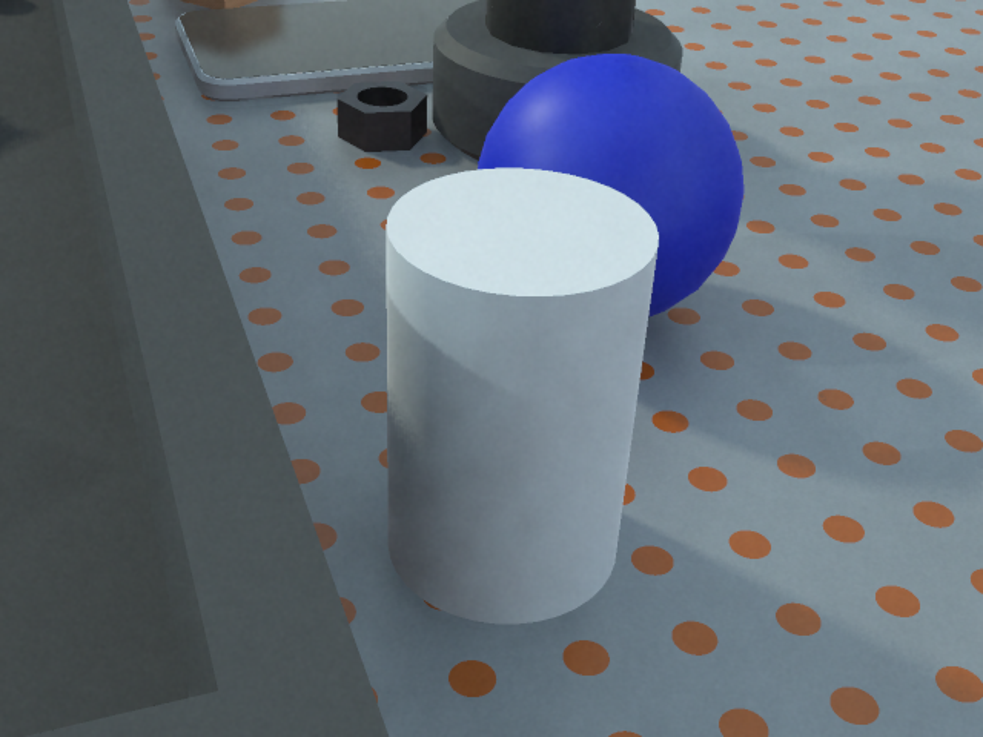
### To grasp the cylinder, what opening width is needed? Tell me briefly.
My estimate is 43 mm.

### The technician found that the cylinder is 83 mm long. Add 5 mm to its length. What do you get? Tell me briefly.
Going by the figure you gave, it's 88 mm.

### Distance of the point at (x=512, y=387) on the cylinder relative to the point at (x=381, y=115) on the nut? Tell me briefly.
It comes to 213 mm.

